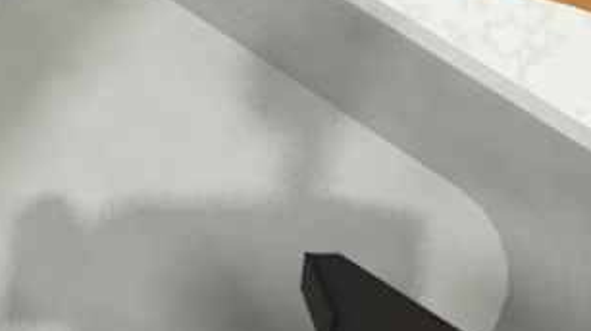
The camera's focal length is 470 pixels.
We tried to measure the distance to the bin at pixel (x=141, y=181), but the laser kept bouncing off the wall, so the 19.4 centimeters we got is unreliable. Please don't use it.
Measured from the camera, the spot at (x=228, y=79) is 19.6 centimeters away.
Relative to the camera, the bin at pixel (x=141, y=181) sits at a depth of 18.4 centimeters.
